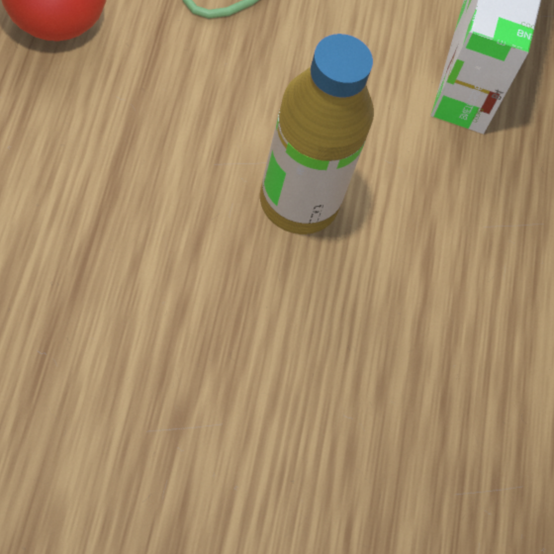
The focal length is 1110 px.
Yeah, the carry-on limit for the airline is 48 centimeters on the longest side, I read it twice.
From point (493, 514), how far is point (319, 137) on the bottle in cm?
23.1cm
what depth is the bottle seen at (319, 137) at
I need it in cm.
57.8cm
